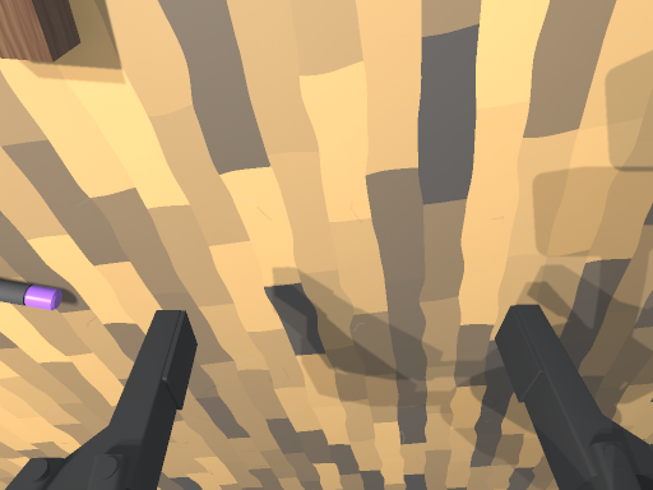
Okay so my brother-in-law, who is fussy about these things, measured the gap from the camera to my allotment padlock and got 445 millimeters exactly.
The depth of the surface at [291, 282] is 186 millimeters.
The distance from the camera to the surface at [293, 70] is 124 millimeters.
